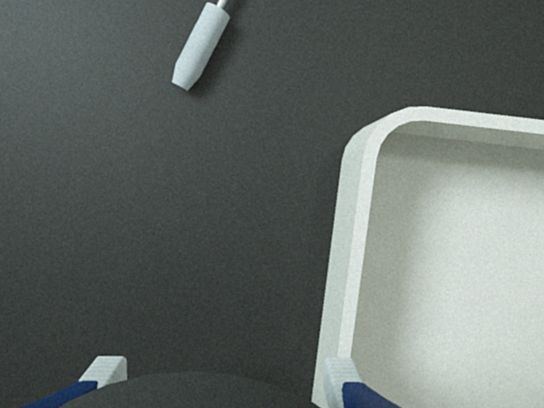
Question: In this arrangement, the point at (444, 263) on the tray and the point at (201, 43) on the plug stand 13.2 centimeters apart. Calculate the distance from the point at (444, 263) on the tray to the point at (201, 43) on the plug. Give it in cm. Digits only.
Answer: 13.2

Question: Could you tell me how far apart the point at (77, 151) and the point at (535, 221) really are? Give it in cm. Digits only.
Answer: 19.2

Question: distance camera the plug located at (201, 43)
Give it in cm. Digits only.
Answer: 16.3

